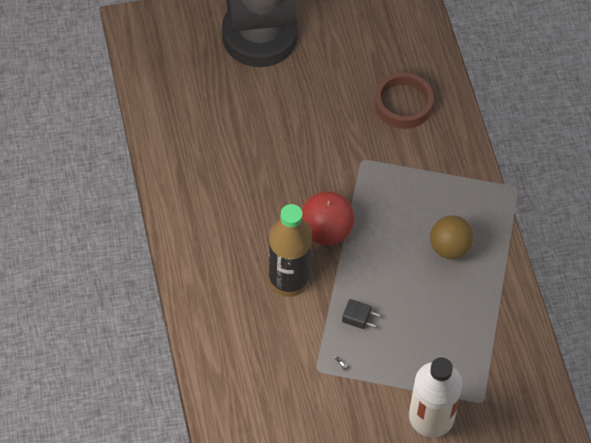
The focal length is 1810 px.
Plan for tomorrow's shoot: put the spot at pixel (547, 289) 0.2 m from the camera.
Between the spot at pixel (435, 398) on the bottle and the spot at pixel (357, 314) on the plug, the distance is 0.2 m.
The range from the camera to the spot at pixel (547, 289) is 3.5 m.
